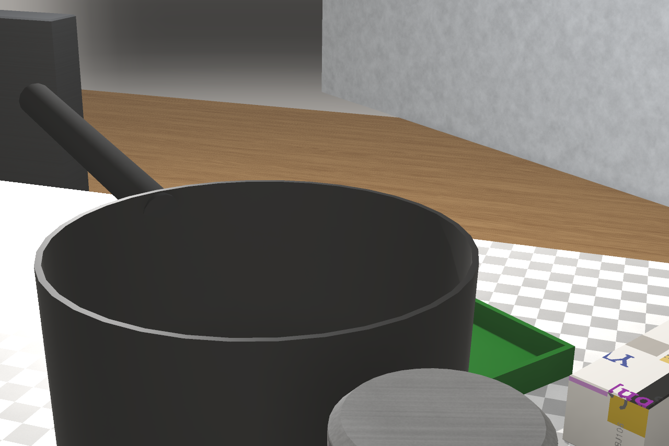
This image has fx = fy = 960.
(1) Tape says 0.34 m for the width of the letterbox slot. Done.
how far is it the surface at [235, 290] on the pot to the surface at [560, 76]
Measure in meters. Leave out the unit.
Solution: 3.901
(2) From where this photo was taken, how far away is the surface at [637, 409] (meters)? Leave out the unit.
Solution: 0.461
